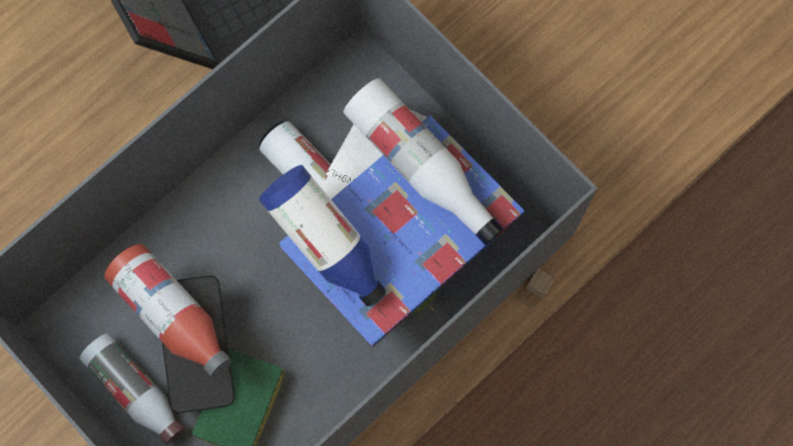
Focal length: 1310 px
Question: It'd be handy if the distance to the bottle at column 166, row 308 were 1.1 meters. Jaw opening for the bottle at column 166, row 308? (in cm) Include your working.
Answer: Distance ≈ 151.2 cm
Endpoints: (151, 330), (189, 296)
Span in the image = √((189 - 151)² + (330 - 296)²) = 51 px
Physical span = distance · span in the image / focal length = 151.2 · 51 / 1310 = 5.9 cm
